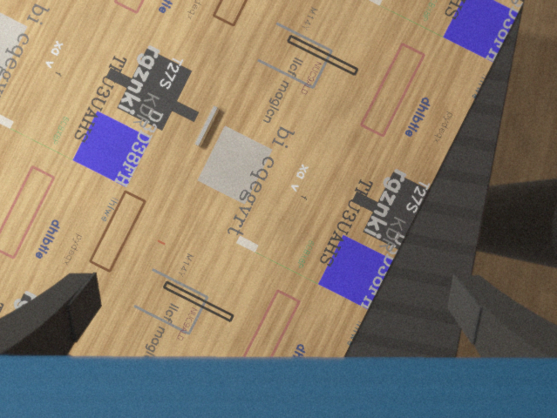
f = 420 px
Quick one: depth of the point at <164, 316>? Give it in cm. Approximately 30 centimetres
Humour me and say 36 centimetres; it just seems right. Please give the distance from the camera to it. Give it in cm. Approximately 30 centimetres
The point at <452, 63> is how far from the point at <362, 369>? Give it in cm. Approximately 29 centimetres
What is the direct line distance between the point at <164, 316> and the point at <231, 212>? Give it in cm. Approximately 9 centimetres
